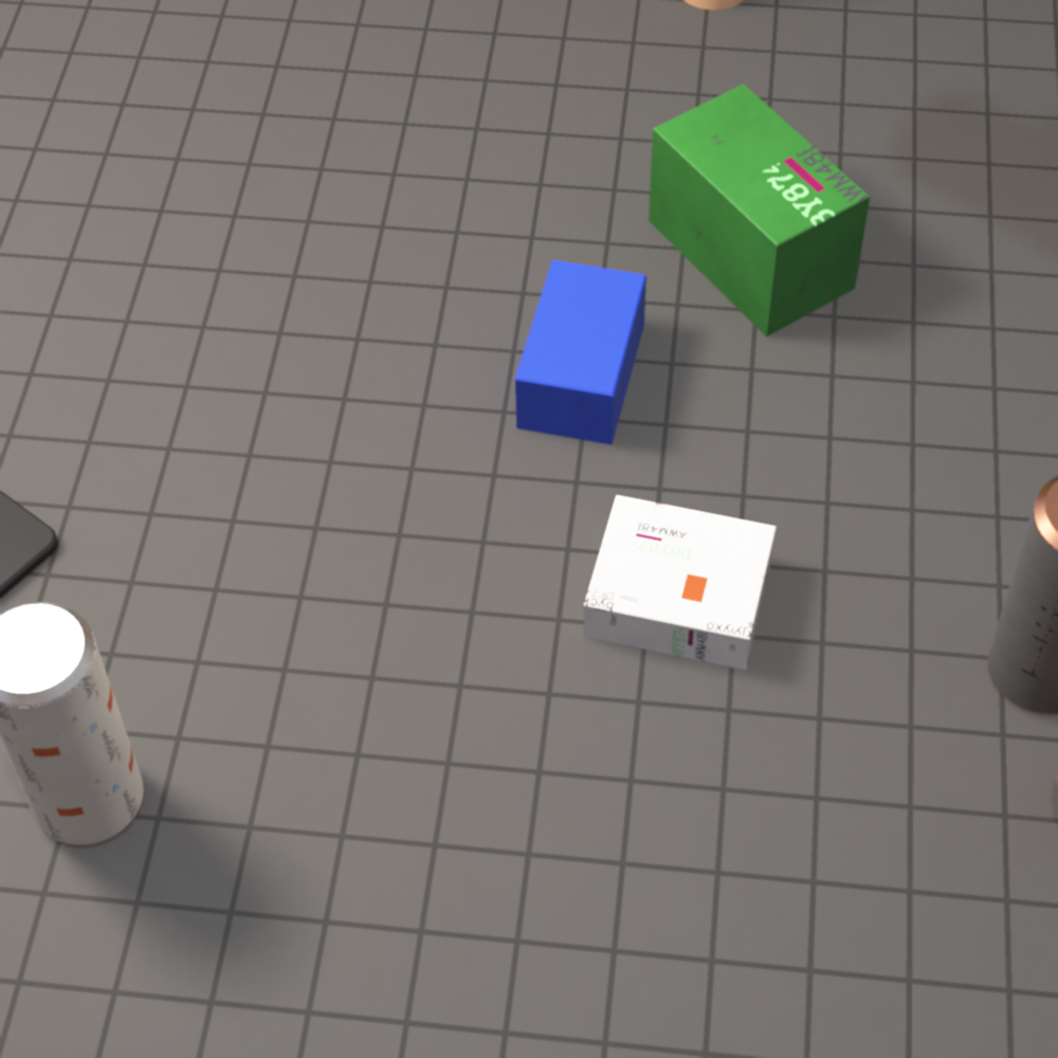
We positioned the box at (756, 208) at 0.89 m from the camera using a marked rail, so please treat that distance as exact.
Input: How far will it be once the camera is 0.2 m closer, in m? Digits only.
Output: 0.69
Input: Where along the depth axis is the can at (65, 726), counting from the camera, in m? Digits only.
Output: 0.709
